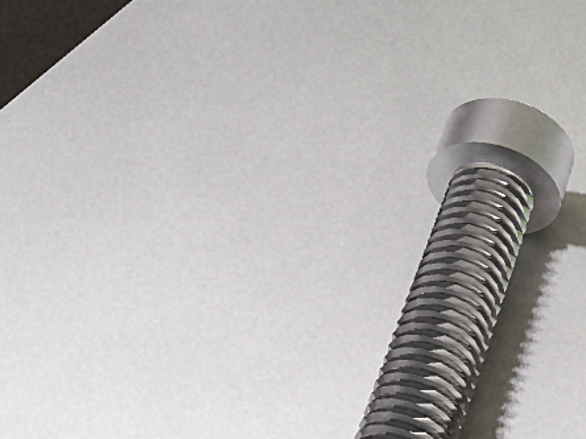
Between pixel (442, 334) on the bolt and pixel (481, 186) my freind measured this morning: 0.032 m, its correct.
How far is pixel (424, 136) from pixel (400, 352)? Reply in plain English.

Straight-line distance, pixel (424, 136) to pixel (400, 352): 0.067 m.

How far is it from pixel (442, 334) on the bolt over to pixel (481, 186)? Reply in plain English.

From pixel (442, 334) on the bolt to pixel (481, 186) it is 0.032 m.

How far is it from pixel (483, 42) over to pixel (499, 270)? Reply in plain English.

The straight-line distance between pixel (483, 42) and pixel (499, 270) is 0.074 m.

